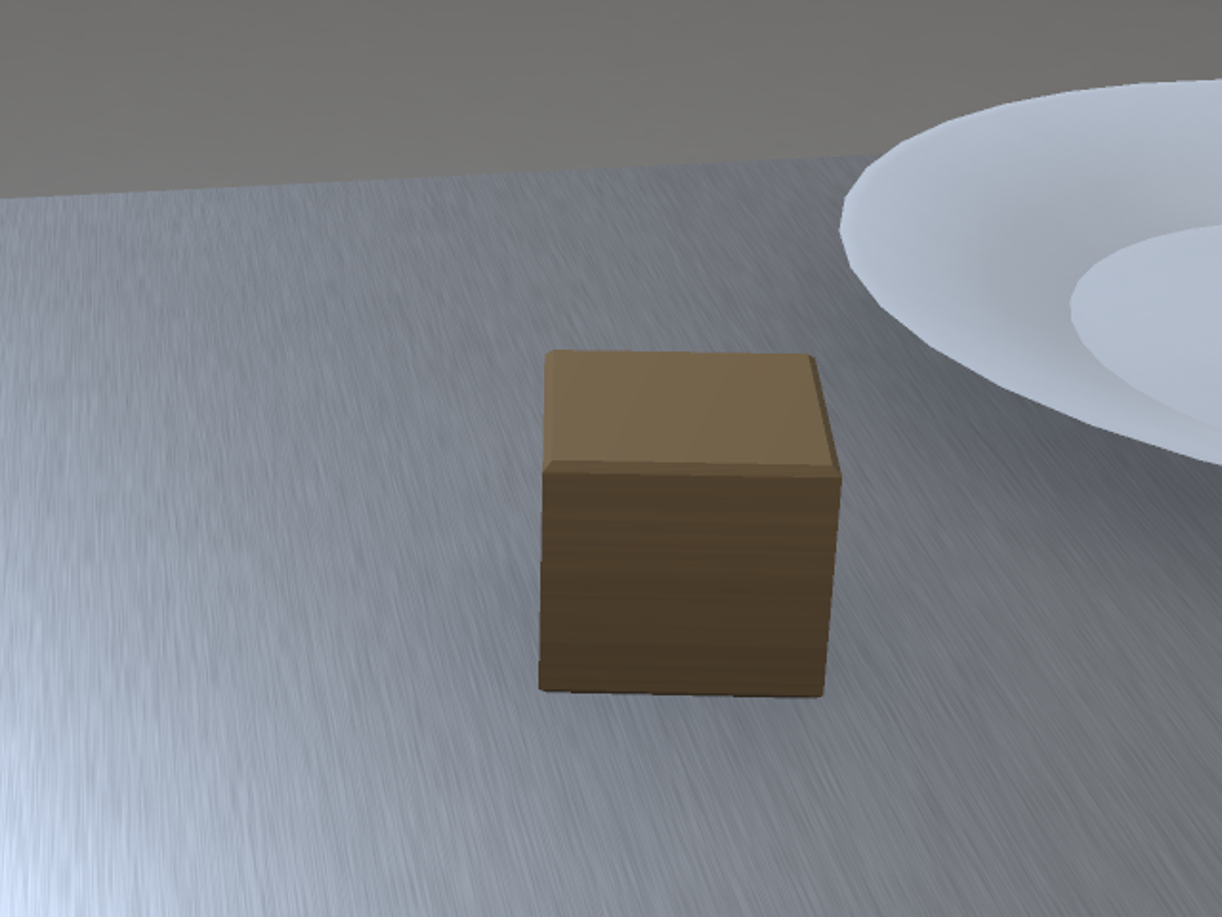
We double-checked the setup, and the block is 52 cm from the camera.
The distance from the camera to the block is 52 cm.
